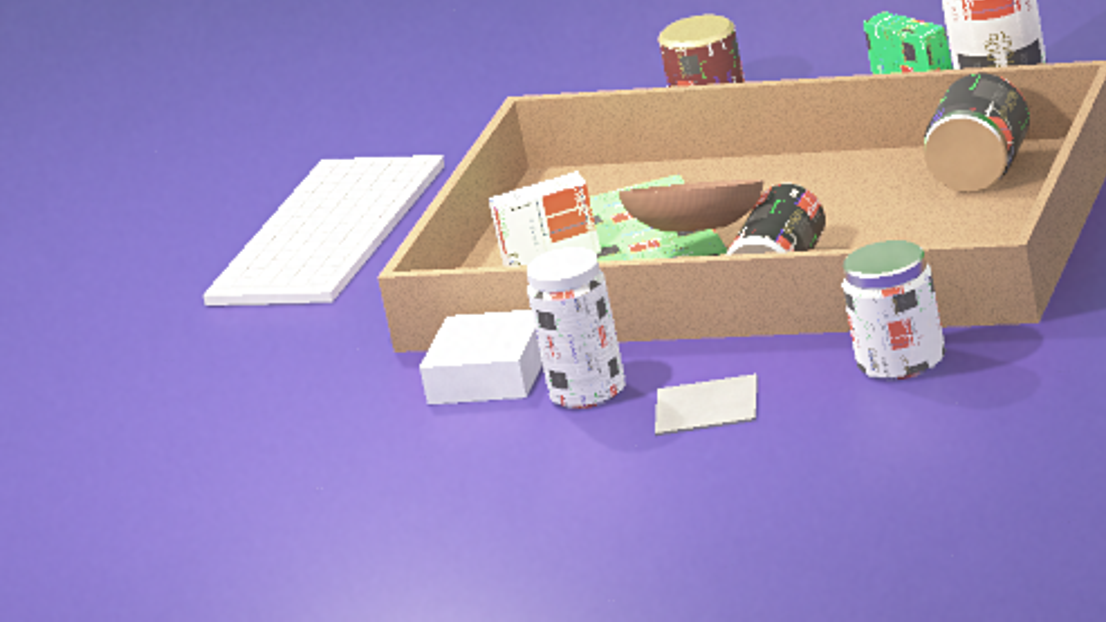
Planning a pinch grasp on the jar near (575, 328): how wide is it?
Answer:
0.07 meters.
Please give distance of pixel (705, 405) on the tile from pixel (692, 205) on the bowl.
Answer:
0.24 meters.
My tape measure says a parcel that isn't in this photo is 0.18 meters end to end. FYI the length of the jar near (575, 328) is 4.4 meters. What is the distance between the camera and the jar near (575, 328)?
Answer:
4.5 meters.
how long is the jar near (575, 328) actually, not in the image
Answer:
Roughly 0.14 meters. The 4.4 meters figure must have the wrong number or unit.
